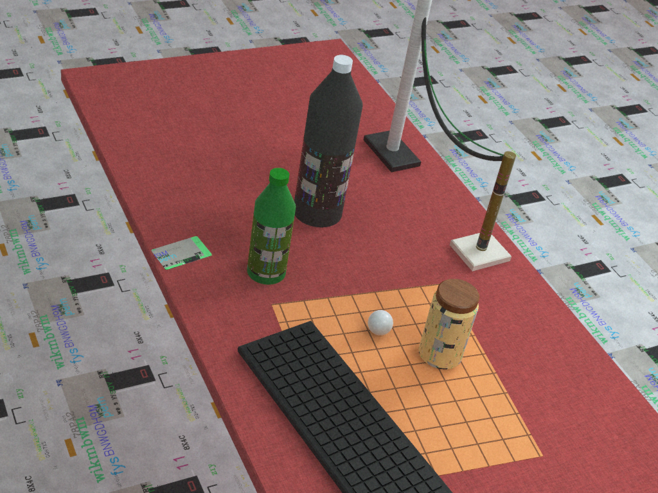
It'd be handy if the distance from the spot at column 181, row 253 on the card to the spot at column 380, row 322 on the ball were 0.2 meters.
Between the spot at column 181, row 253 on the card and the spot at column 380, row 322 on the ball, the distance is 0.36 meters.
